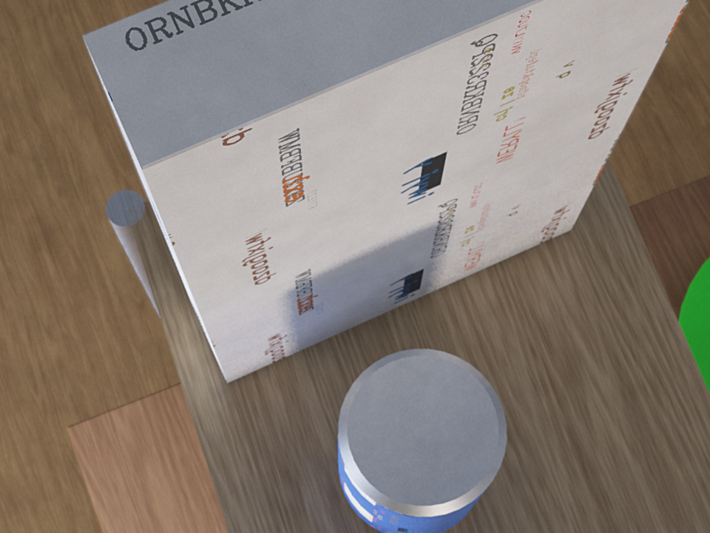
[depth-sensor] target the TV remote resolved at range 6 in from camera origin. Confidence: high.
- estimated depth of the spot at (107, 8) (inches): 91
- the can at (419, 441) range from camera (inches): 23
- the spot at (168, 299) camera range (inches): 28
